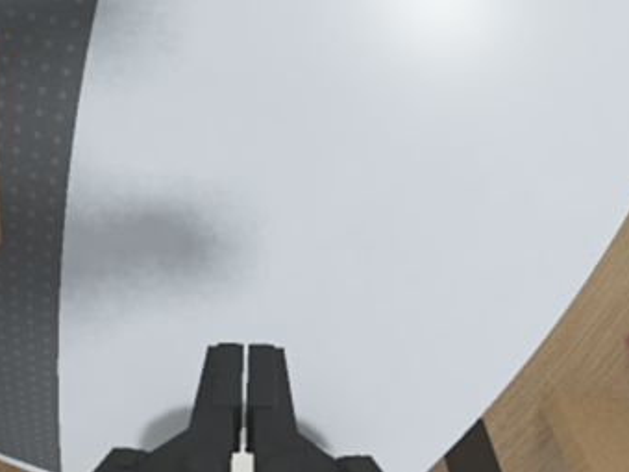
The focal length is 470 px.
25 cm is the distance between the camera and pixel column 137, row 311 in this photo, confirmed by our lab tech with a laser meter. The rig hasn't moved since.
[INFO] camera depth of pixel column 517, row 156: 22 cm
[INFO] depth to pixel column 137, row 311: 25 cm
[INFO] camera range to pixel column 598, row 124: 21 cm
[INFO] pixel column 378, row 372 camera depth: 28 cm
